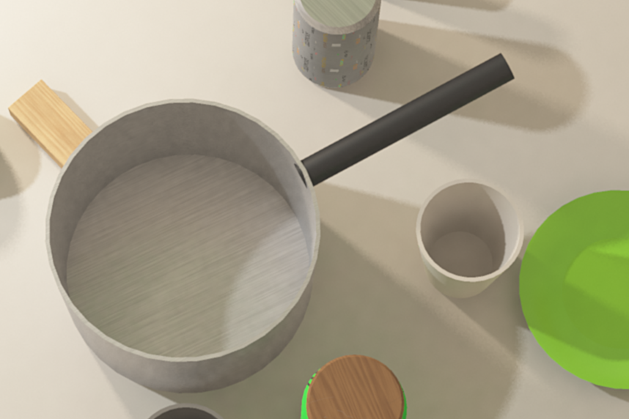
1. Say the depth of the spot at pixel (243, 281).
5.6 ft.
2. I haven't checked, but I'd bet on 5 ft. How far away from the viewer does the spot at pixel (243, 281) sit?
5.6 ft.
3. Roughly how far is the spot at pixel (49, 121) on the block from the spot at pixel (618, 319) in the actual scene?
1.5 ft.
